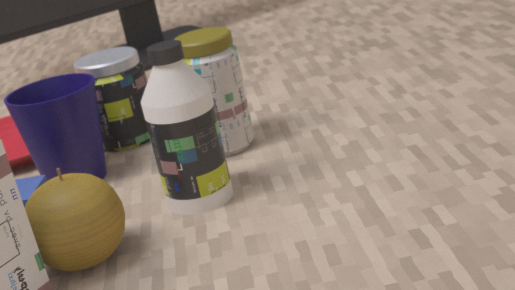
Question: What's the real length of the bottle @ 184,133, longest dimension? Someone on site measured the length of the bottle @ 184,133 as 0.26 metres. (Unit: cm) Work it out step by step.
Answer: Physical span = 26.0 cm (given)
No estimate is needed, so the answer is 26.0 cm.
